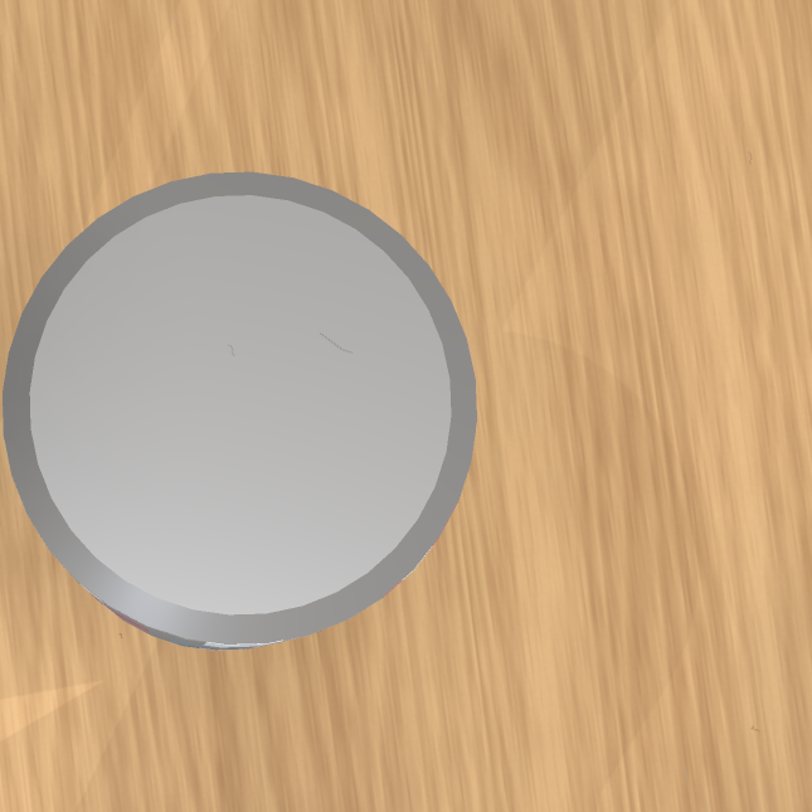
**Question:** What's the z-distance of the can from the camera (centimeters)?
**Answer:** 36.5

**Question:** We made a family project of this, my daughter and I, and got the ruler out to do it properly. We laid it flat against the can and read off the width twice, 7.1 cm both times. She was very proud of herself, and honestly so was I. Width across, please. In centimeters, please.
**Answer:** 7.1

